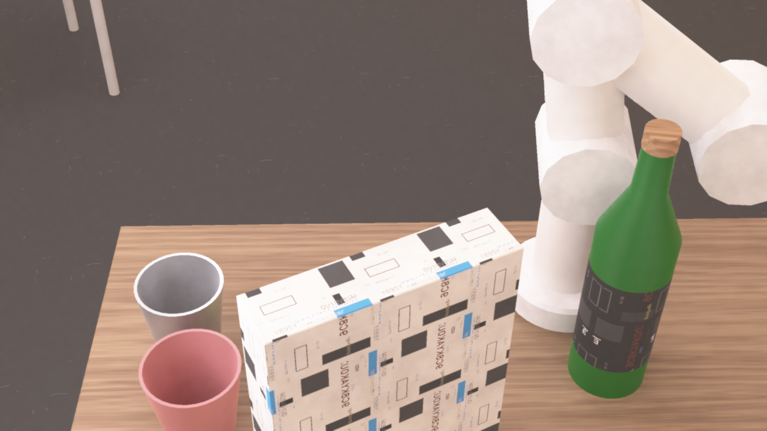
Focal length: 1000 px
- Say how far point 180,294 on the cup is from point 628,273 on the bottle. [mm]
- It comes to 443 mm.
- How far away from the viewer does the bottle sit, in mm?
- About 871 mm from the camera.
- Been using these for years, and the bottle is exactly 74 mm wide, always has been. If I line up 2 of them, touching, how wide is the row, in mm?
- Going by the figure you gave, it's 148 mm.
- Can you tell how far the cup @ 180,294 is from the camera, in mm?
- 1015 mm from the camera.
